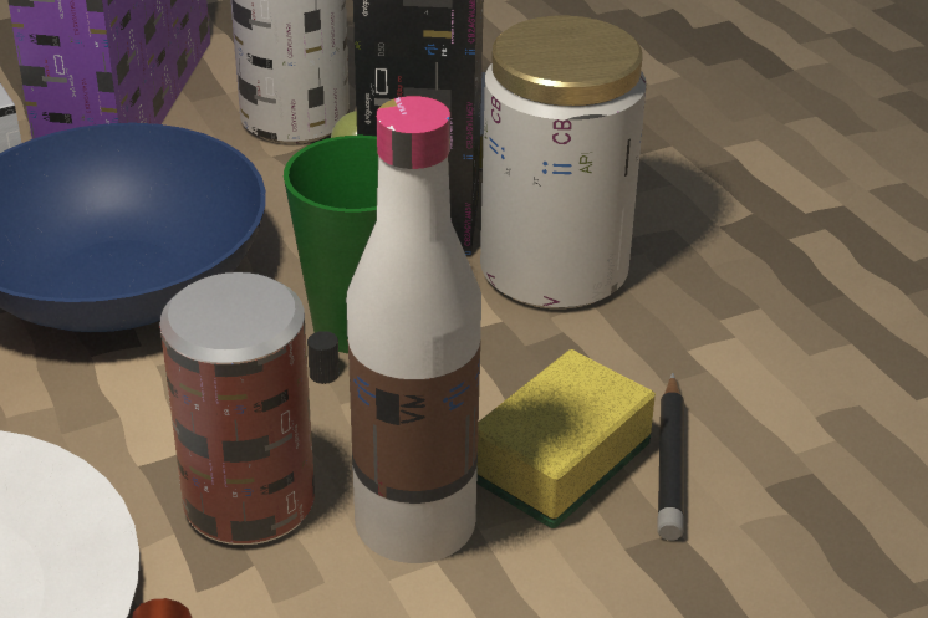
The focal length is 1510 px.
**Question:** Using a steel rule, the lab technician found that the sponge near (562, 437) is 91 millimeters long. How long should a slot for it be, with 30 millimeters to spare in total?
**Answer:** 121 millimeters

